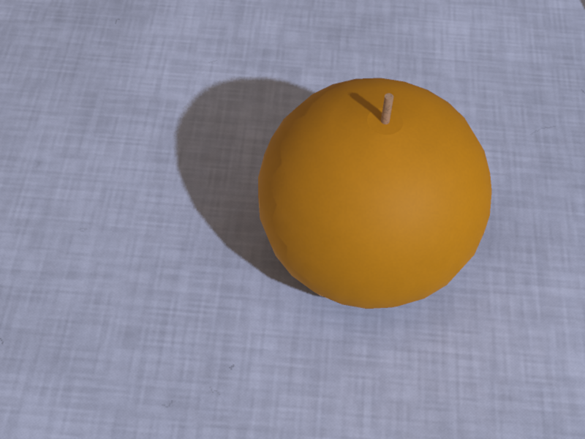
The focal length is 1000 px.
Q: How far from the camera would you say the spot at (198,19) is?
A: 40.7 centimeters.
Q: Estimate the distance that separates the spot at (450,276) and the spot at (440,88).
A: 11.2 centimeters.
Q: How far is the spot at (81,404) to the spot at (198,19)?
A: 17.4 centimeters.
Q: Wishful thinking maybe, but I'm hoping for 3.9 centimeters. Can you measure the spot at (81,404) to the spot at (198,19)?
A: 17.4 centimeters.
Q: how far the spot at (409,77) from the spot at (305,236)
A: 12.7 centimeters.
